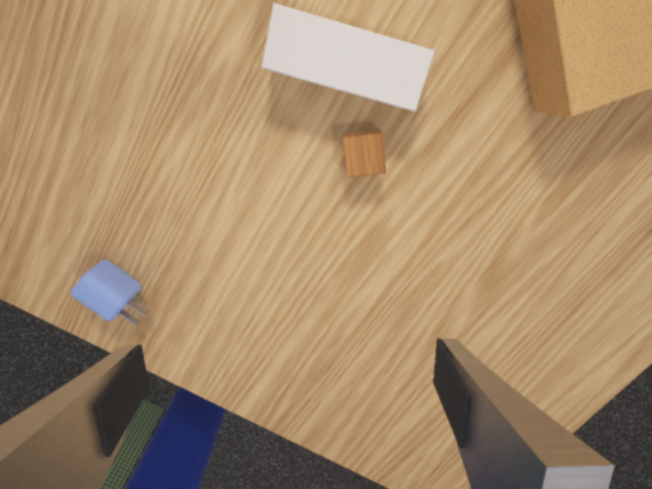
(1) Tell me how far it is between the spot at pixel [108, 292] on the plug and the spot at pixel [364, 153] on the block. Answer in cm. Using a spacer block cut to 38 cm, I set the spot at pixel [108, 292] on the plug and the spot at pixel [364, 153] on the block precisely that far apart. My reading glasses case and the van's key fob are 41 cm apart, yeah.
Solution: 38 cm
